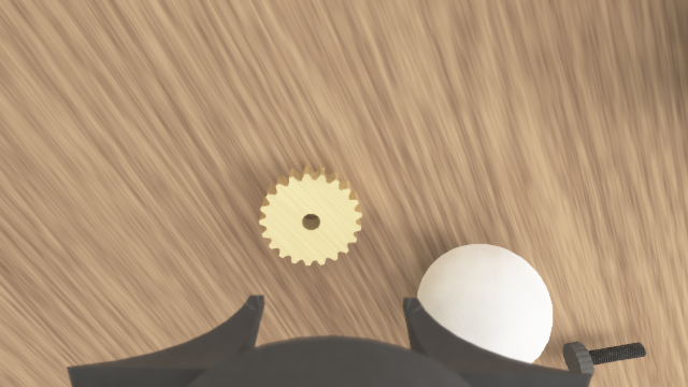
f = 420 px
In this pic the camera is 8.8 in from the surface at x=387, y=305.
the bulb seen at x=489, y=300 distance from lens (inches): 6.5
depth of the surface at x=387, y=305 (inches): 8.8
